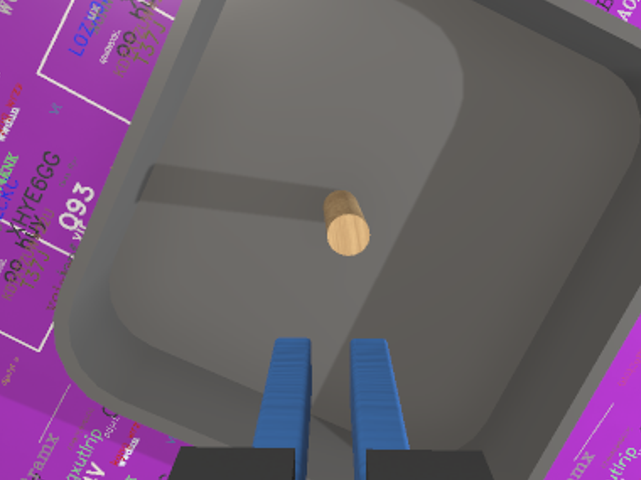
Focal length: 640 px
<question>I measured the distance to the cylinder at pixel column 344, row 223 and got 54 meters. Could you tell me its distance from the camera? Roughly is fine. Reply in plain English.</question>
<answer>I think there's been a mix-up: it looks like 0.32 meters, not 54 meters.</answer>
